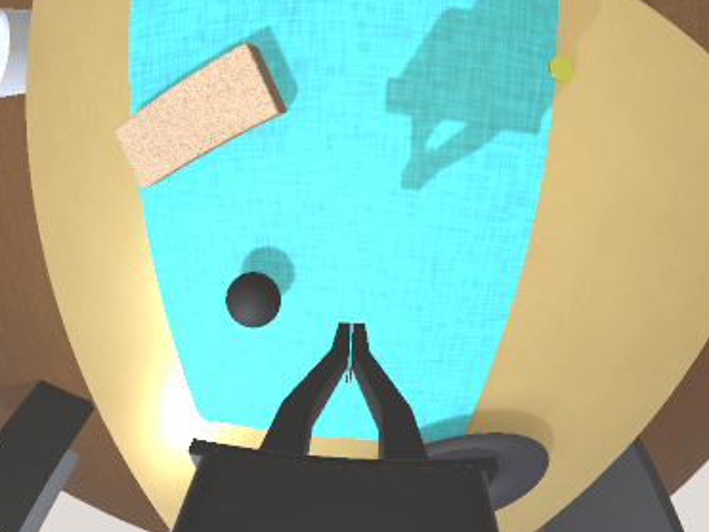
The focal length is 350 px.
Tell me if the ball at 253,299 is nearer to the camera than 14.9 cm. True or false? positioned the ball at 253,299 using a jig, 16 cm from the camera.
False.
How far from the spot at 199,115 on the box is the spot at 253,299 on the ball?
~8.8 cm.
